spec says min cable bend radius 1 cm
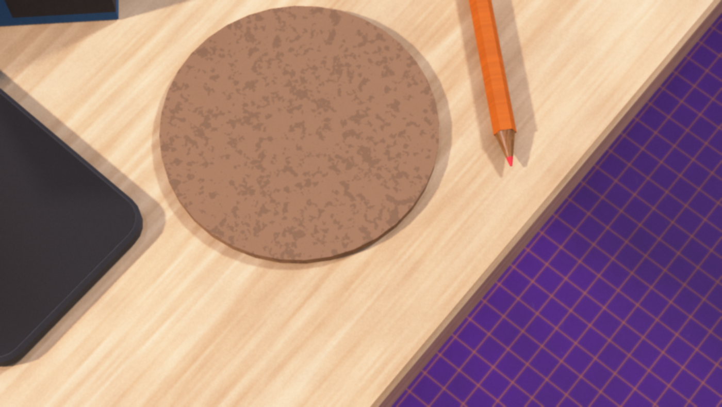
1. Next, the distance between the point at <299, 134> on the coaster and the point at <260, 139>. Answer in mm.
As the crow flies, the point at <299, 134> on the coaster to the point at <260, 139> is 15 millimeters.
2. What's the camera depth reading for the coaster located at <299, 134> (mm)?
The range from the camera to the coaster located at <299, 134> is 499 millimeters.
